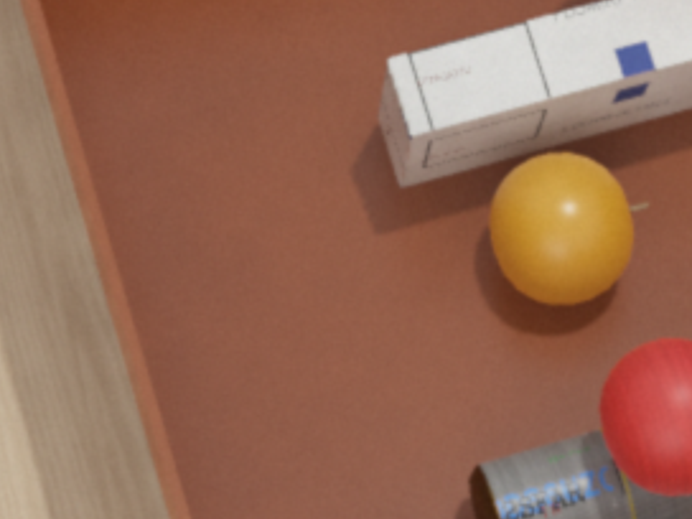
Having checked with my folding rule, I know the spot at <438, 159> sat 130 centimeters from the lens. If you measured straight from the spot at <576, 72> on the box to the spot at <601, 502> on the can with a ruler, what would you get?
19.2 centimeters
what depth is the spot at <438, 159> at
130 centimeters
